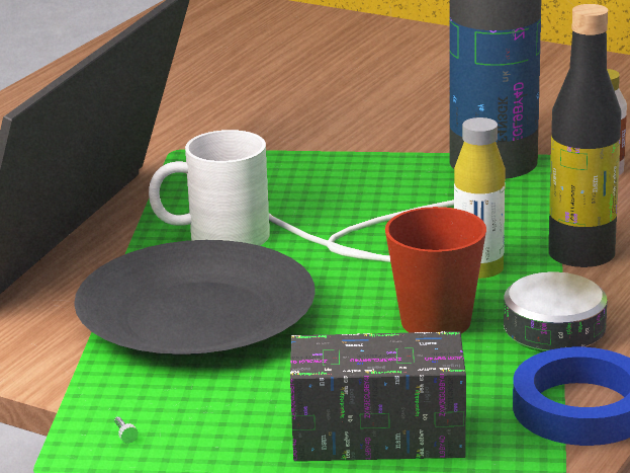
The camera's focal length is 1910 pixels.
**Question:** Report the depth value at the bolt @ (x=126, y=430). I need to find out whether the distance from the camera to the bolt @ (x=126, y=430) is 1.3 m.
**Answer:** approximately 1.46 m

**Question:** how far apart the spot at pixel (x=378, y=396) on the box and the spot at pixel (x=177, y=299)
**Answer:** approximately 0.31 m

